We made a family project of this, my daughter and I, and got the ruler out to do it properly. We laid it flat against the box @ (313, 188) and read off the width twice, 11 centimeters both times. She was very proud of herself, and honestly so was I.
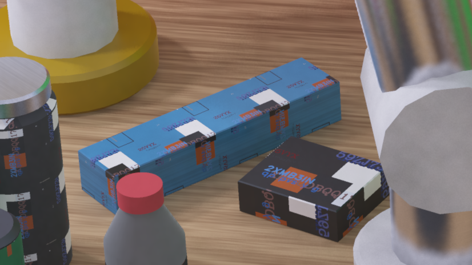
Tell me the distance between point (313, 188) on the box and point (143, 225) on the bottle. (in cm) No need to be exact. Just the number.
26
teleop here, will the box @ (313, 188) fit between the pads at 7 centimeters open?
No
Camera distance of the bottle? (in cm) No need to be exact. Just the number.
228
